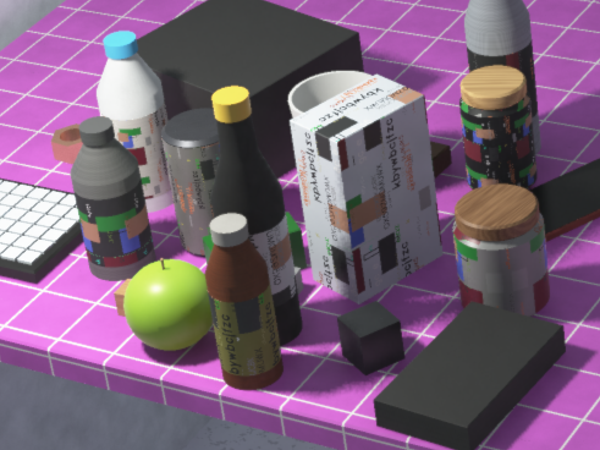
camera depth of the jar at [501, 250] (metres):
2.04
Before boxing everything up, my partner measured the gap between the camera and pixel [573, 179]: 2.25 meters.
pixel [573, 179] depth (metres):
2.25
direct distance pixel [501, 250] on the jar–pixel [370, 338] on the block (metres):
0.13
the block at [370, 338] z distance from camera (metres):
2.03
